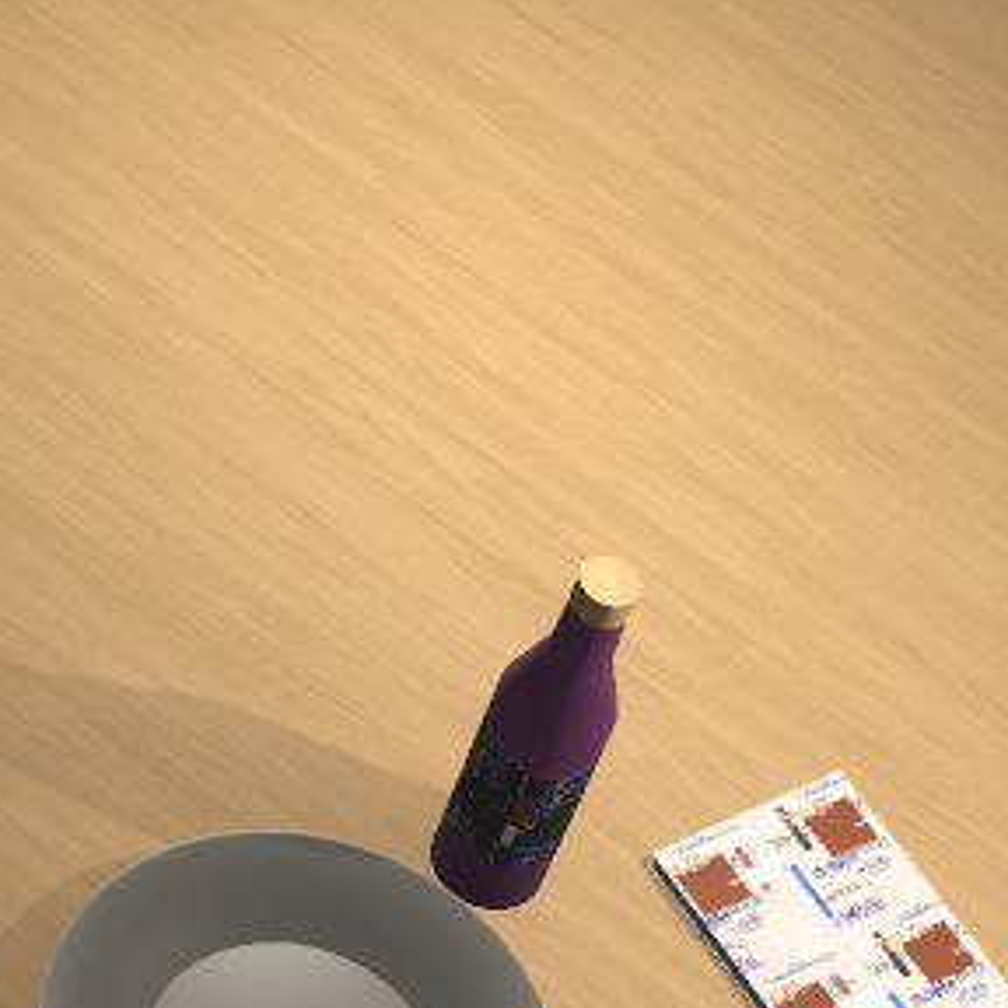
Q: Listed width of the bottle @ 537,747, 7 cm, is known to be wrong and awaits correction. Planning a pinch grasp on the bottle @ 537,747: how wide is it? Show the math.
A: Distance ~ 188.9 cm
Endpoints: (487, 707), (600, 755)
Span in pixels = sqrt((600 - 487)**2 + (755 - 707)**2) = 123 px
Focal length ~ 3940 px
Physical span = distance * span in pixels / focal length = 188.9 * 123 / 3940 = 5.9 cm
